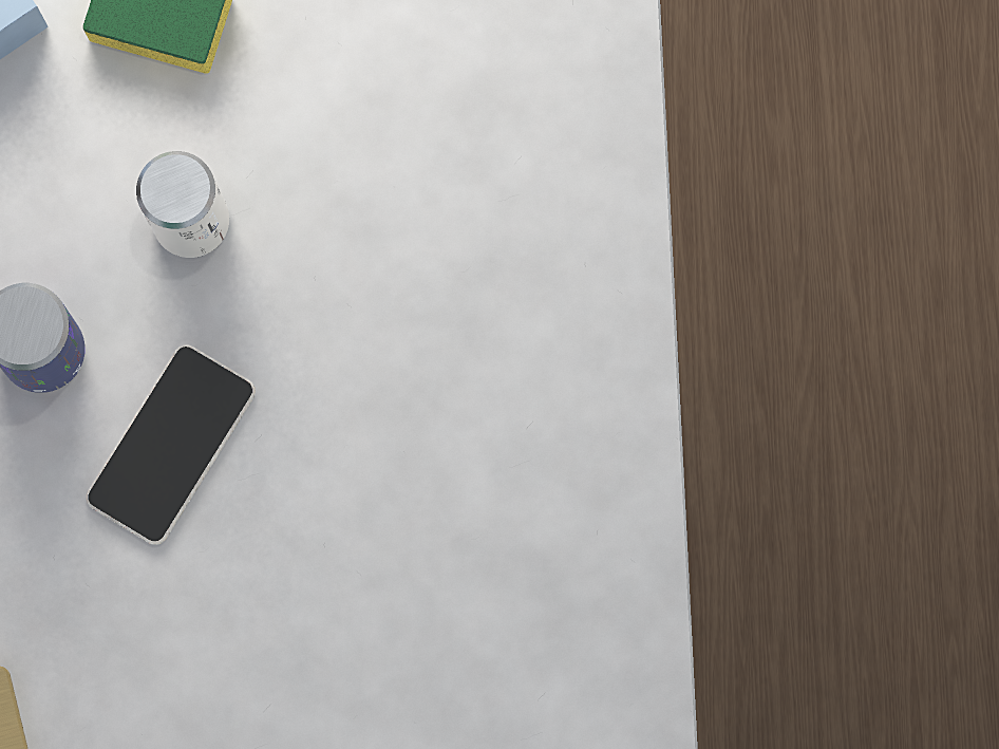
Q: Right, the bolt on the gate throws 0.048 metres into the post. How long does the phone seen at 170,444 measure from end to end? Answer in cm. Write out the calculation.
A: Distance from the camera ≈ 385.2 cm
Edges: (120, 526), (221, 363)
Size in the image = √((221 − 120)² + (526 − 363)²) = 192 px
Focal length ≈ 4580 px
Physical size = distance from the camera × size in the image / focal length = 385.2 × 192 / 4580 = 16.1 cm
